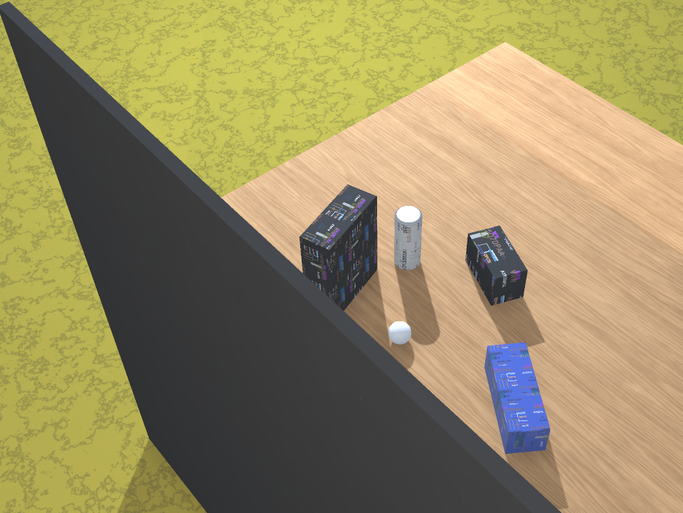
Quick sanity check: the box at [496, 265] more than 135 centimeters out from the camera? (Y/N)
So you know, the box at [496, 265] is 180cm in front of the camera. Y
